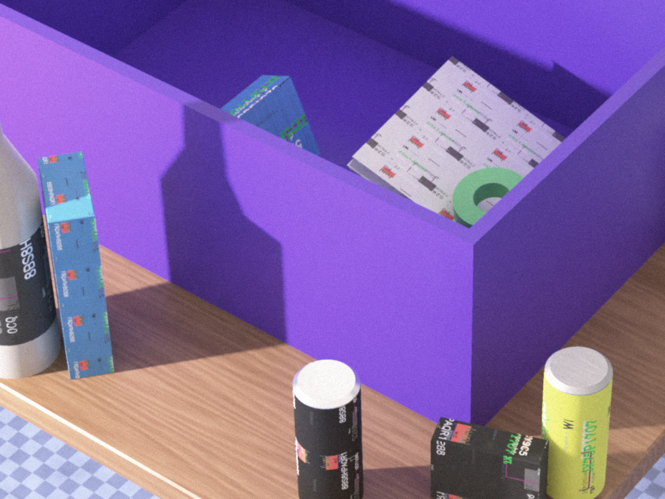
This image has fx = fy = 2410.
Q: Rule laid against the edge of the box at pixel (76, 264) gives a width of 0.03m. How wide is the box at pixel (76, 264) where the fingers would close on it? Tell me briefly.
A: 0.03m
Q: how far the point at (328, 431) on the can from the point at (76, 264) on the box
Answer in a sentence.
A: I get 0.2m.
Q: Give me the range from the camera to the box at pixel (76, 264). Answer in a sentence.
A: It's 1.51m away.
